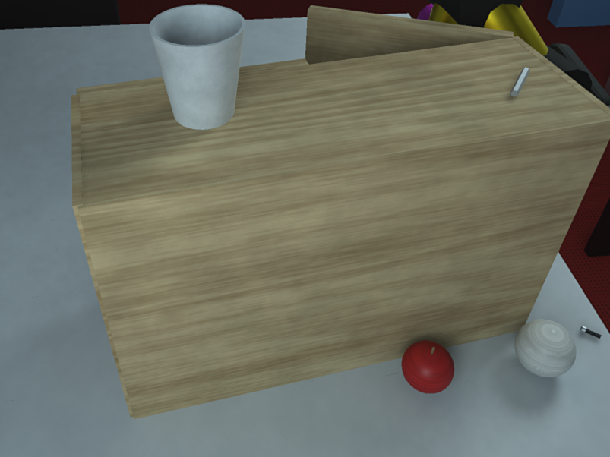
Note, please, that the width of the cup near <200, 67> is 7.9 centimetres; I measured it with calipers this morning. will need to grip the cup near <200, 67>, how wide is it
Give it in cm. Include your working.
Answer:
Physical size = 7.9 cm (from the question)
So the width is 7.9 cm.
